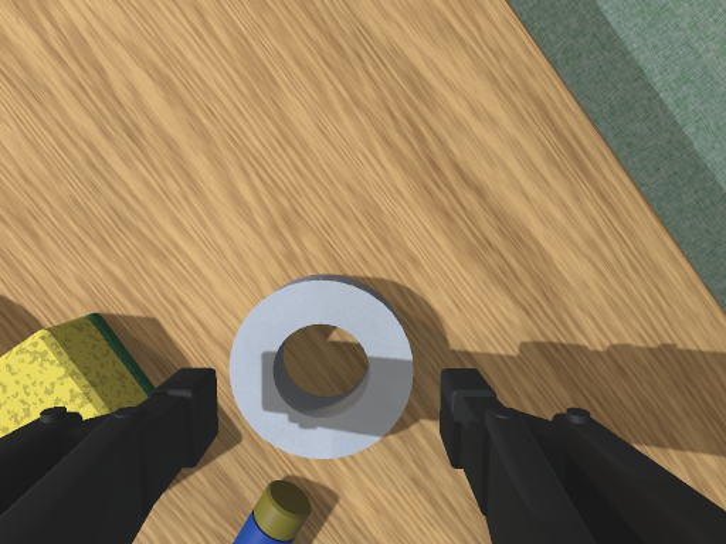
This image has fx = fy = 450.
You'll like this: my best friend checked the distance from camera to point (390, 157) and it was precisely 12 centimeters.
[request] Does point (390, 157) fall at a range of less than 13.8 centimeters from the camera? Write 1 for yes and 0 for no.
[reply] 1
